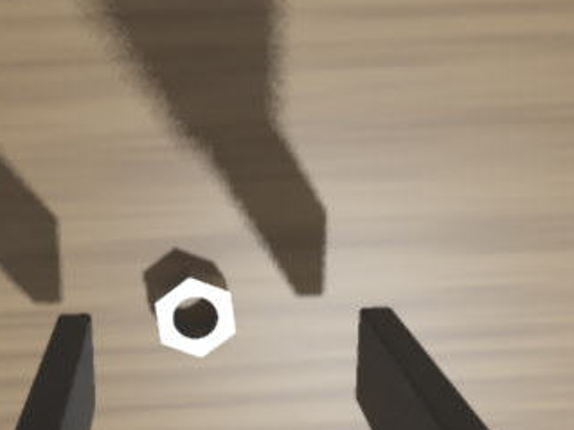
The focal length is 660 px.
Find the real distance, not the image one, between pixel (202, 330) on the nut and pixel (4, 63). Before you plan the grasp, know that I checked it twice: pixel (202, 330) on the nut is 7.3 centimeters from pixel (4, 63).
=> 7.3 centimeters.
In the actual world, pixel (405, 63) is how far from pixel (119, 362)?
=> 9.4 centimeters.
